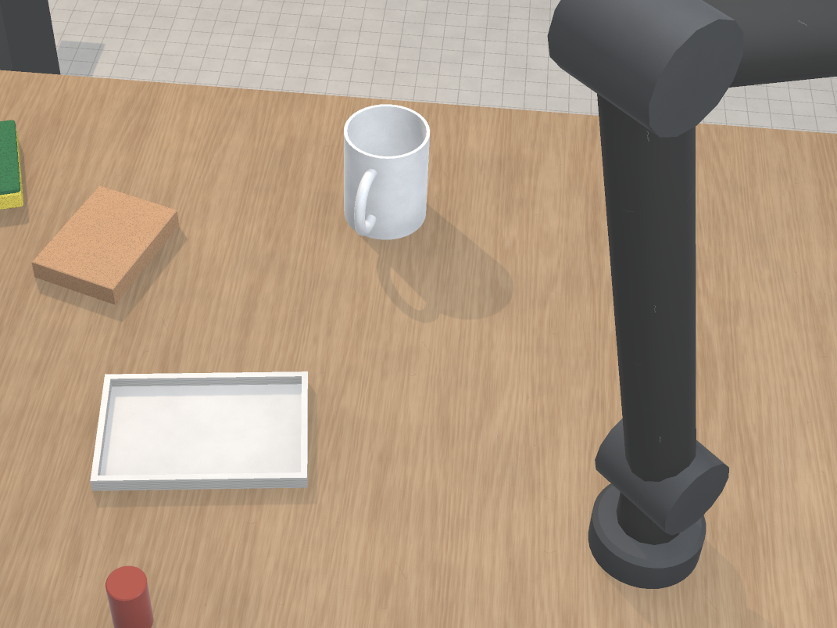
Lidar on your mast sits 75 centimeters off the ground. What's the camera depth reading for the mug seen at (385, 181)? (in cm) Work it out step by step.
Physical size ≈ 12.5 cm
Opposite edges: (386, 104), (386, 239)
Size in the image = 239 − 104 = 135 px
Focal length ≈ 1460 px
Distance = focal length × physical size / size in the image = 1460 × 12.5 / 135 = 135.2 cm
